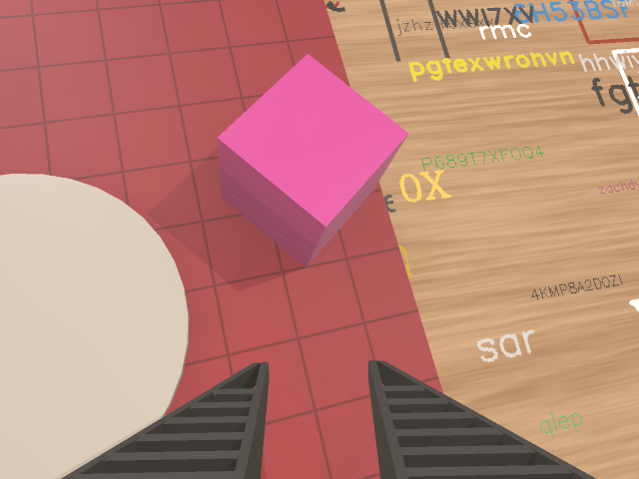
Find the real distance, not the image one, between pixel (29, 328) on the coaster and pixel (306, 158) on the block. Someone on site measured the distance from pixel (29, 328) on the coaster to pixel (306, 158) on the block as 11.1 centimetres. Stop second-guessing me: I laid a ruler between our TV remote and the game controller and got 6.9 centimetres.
11.1 centimetres.
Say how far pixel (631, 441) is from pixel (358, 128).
16.2 centimetres.
